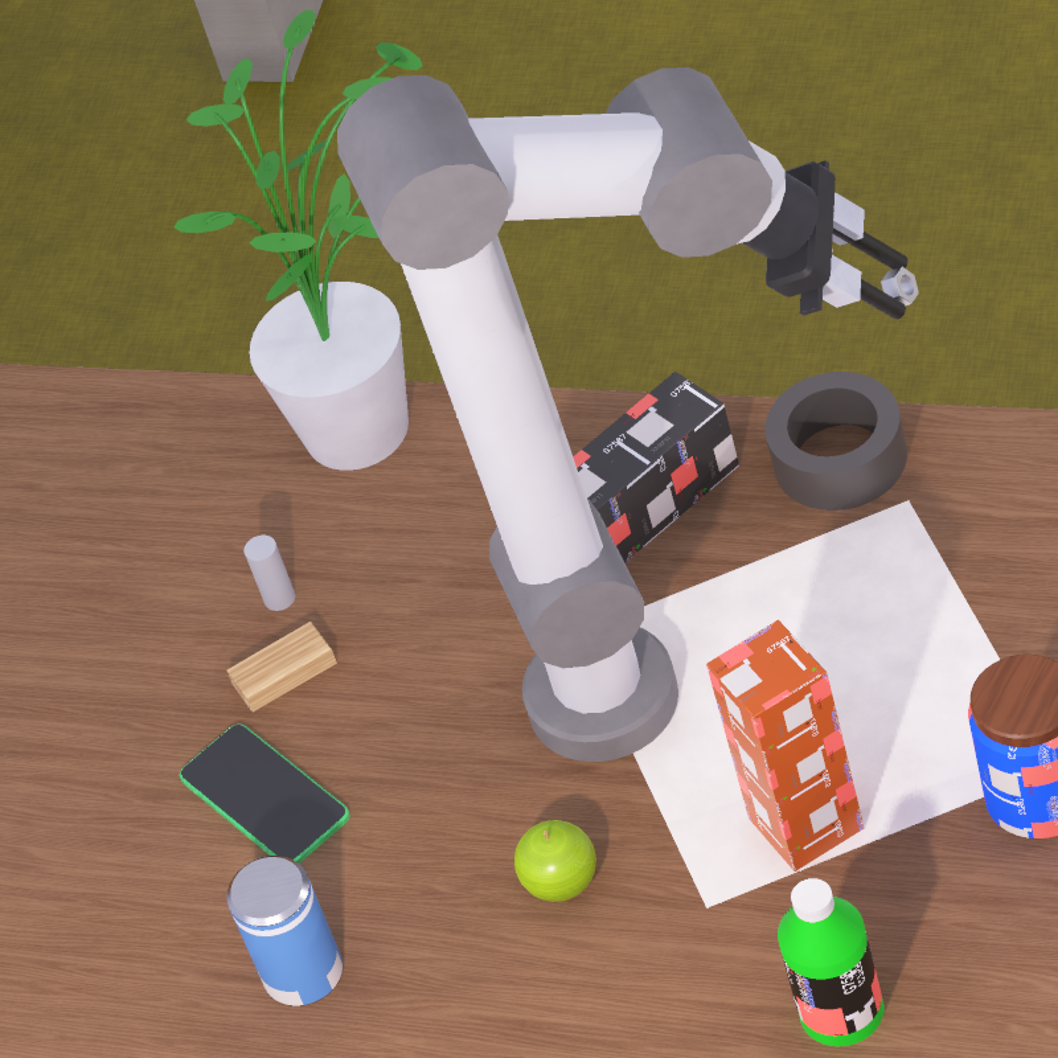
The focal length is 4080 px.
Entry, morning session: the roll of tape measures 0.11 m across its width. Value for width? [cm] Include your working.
Real span ≈ 11.0 cm, as given
Answer: 11.0 cm
